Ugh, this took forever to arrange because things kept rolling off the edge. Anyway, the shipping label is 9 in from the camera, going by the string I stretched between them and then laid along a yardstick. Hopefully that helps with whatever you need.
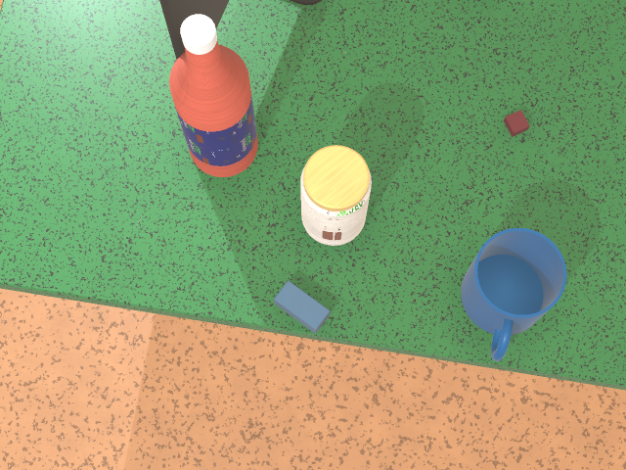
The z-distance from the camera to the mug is 49 in.
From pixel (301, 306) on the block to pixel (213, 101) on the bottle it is 10 in.
